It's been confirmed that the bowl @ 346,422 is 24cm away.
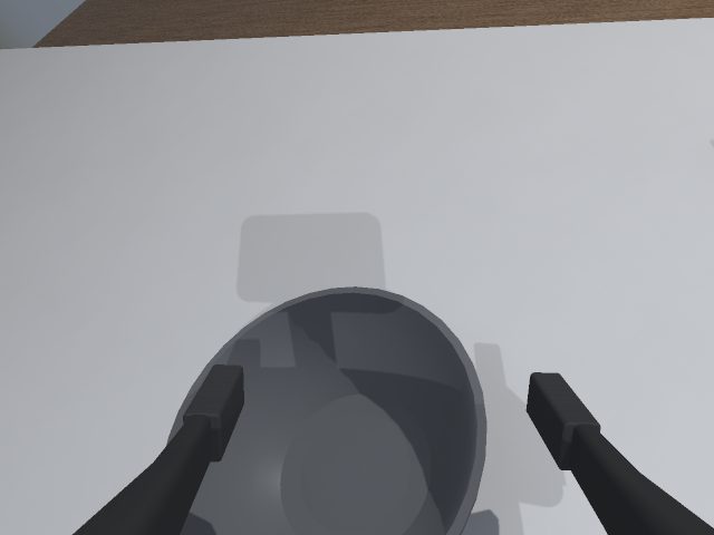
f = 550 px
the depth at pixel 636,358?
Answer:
21.6cm.
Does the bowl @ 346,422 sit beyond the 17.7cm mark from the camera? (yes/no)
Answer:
Yes.
